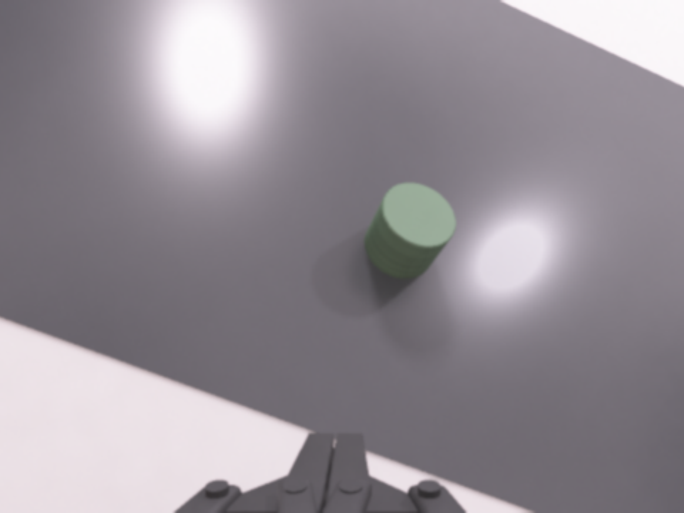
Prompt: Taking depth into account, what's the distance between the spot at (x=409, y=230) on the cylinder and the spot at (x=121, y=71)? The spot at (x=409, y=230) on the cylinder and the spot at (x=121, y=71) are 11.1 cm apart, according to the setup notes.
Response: 11.1 cm

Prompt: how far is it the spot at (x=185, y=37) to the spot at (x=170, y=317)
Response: approximately 11.2 cm

